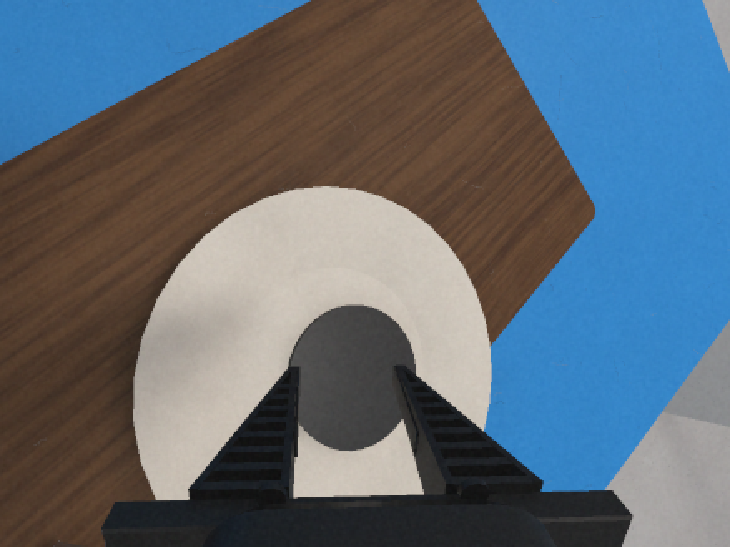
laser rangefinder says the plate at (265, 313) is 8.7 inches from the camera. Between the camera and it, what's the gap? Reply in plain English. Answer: The depth is 8.7 inches.
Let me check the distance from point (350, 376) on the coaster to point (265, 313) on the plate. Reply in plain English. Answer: It comes to 2.6 inches.
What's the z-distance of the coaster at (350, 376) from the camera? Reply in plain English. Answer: 9.5 inches.
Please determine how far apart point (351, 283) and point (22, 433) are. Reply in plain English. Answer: I get 7.2 inches.
